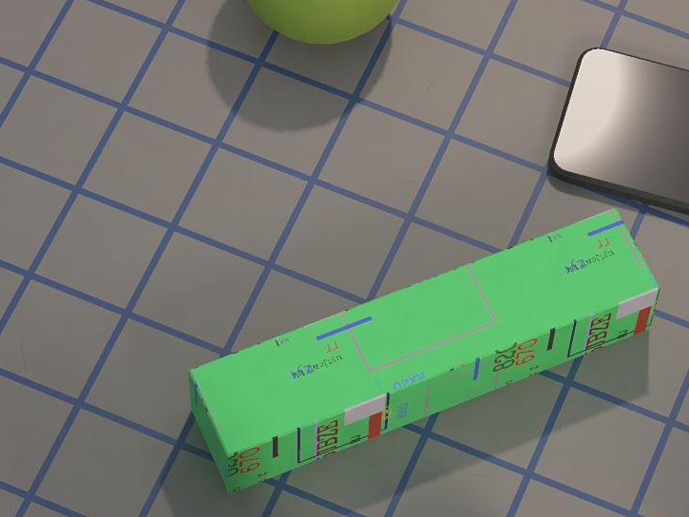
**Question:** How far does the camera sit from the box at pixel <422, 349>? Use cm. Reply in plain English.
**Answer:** 110.6 cm.

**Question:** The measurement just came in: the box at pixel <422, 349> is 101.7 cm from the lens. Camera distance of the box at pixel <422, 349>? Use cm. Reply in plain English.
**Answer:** According to the information above, 101.7 cm.

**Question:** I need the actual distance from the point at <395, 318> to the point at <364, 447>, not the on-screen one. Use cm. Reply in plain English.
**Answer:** Straight line: 5.3 cm.

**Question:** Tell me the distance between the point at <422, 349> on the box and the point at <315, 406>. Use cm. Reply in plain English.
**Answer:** Straight line: 4.7 cm.

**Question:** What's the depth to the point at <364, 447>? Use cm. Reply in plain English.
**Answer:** Depth: 103.7 cm.

